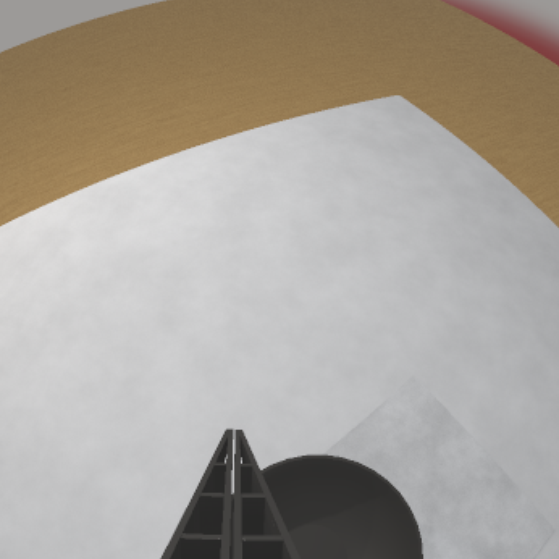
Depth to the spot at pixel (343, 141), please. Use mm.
769 mm.
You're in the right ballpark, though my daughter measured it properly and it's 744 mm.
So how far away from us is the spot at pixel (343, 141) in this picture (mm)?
744 mm.
